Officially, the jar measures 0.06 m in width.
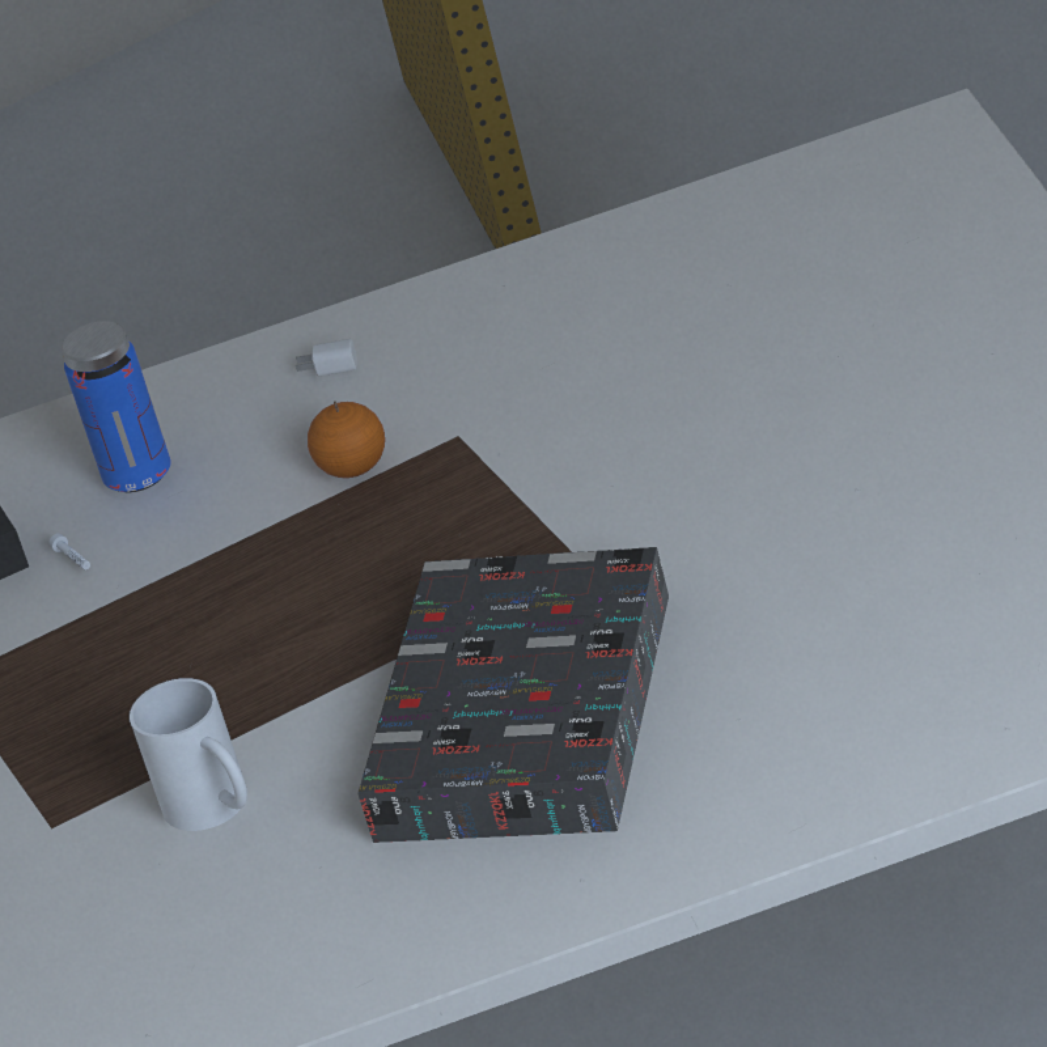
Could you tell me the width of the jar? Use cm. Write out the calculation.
True size: about 6.0 cm (from the question)
Answer: 6.0 cm
